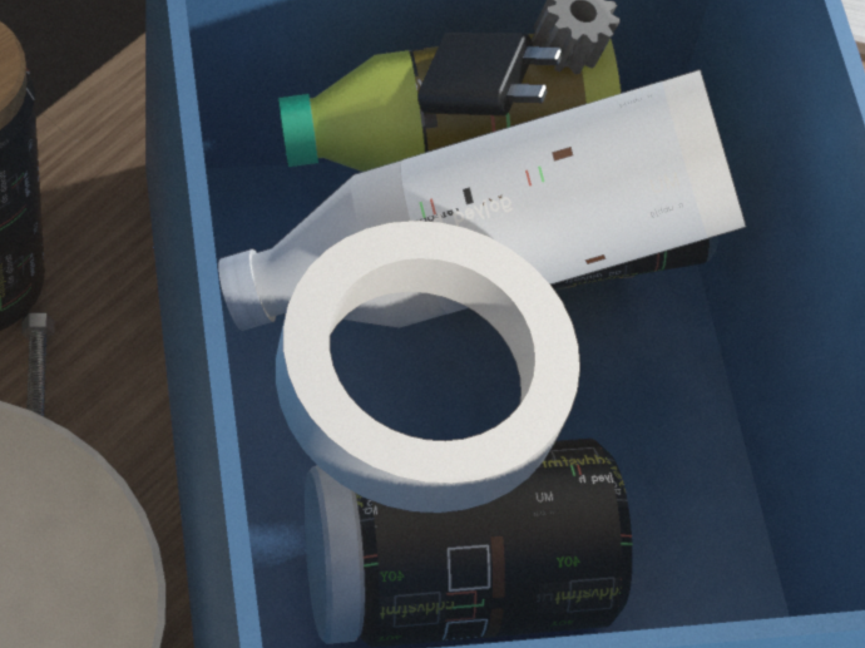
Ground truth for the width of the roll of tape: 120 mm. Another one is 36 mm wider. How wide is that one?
156 mm.
